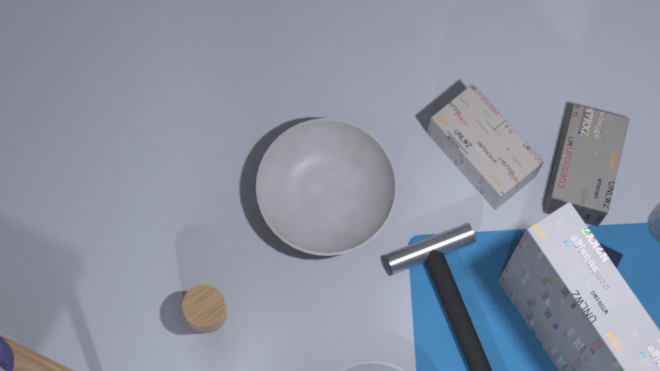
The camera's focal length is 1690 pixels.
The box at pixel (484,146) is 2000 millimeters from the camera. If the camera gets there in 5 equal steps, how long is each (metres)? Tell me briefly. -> That comes to 0.4 metres.
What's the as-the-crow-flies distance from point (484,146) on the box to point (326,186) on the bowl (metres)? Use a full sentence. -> The direct distance between point (484,146) on the box and point (326,186) on the bowl works out to 0.2 metres.
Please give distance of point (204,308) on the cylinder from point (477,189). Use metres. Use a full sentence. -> Going straight from point (204,308) on the cylinder to point (477,189) covers 0.36 metres.
